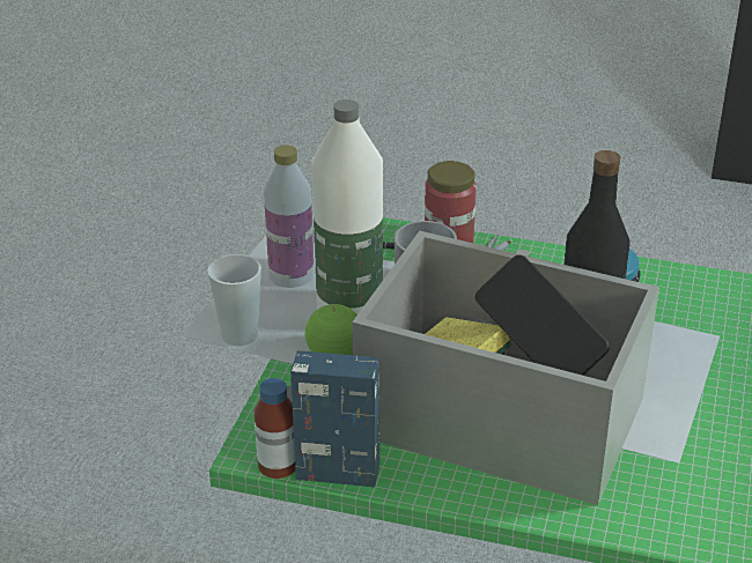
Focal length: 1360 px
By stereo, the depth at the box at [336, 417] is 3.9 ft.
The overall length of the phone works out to 0.4 ft.
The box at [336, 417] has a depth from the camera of 3.9 ft.
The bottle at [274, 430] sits 4 ft from the camera.
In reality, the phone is 0.2 ft wide.
